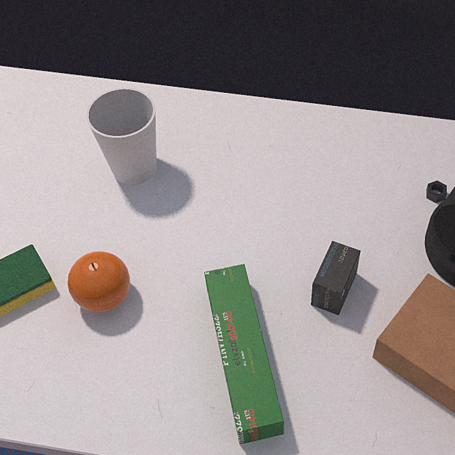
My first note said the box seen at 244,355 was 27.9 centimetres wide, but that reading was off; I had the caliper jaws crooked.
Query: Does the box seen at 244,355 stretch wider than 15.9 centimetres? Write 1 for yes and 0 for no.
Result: 0
